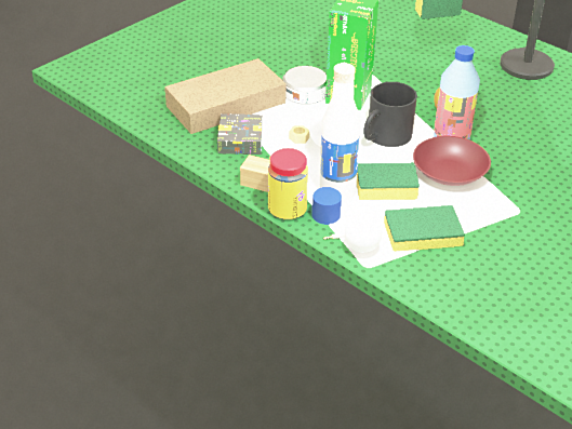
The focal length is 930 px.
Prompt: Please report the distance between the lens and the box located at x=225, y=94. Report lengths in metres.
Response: 1.66 m

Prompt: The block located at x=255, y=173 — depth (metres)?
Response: 1.5 m

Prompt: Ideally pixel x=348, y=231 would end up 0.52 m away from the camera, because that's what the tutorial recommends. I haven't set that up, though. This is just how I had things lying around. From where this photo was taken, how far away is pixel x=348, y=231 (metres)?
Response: 1.38 m

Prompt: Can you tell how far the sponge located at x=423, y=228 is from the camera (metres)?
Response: 1.42 m

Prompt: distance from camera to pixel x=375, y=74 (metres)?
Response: 1.8 m

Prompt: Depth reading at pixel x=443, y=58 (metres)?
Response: 1.84 m

